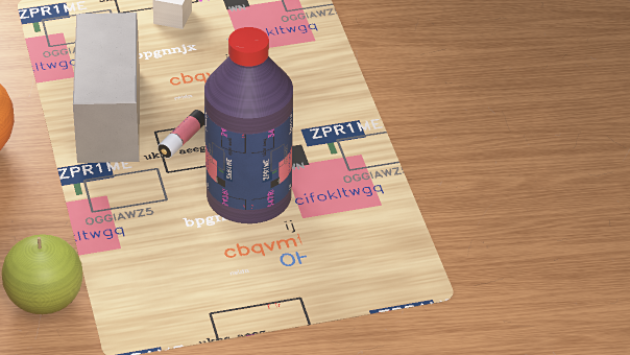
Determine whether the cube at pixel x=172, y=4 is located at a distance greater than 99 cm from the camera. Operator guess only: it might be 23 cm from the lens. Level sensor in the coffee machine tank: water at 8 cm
yes
